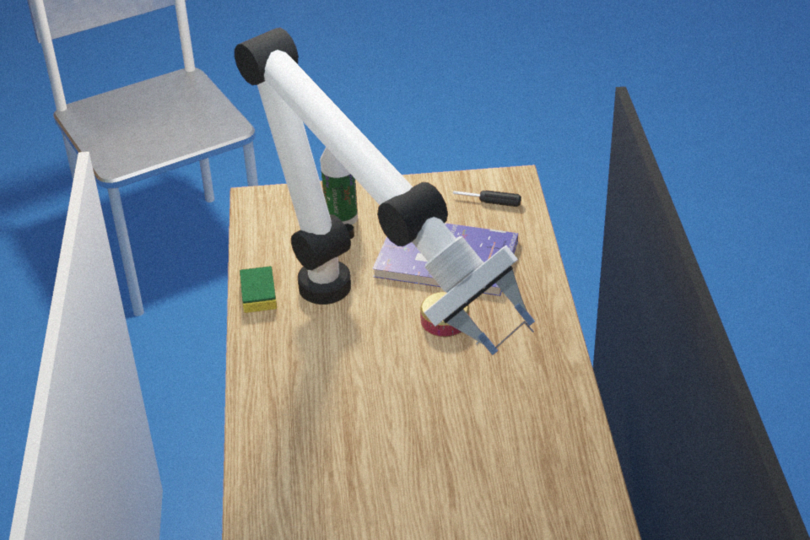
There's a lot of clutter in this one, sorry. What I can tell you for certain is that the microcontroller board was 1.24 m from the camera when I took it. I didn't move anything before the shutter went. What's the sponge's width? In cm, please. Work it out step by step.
Distance from the camera ≈ 235.3 cm
Edges: (242, 291), (273, 287)
Size in the image = sqrt((273 - 242)^2 + (291 - 287)^2) = 31 px
Focal length ≈ 1340 px
Physical size = distance from the camera * size in the image / focal length = 235.3 * 31 / 1340 = 5.4 cm
